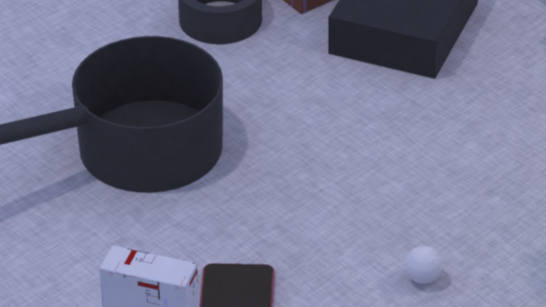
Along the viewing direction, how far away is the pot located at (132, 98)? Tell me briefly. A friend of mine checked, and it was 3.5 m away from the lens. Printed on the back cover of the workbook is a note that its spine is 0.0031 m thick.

The camera is 3.5 m from the pot located at (132, 98).

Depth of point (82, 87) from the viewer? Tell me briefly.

It's 3.4 m away.

